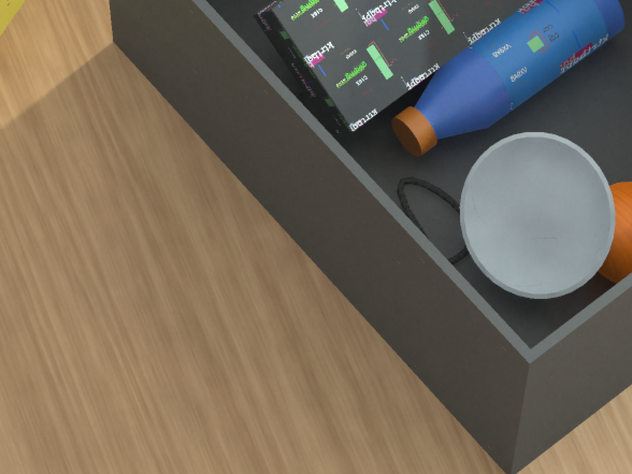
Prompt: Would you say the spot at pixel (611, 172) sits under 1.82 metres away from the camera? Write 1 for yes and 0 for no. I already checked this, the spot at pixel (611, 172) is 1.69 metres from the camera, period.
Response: 1.

